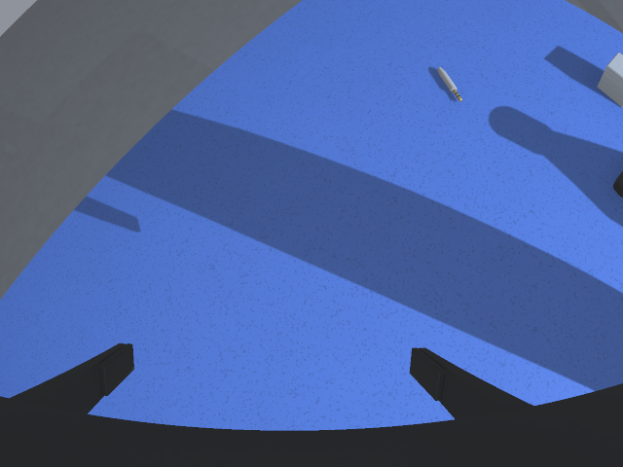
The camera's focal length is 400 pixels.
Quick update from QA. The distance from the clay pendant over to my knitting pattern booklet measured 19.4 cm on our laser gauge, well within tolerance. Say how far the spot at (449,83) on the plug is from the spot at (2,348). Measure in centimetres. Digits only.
55
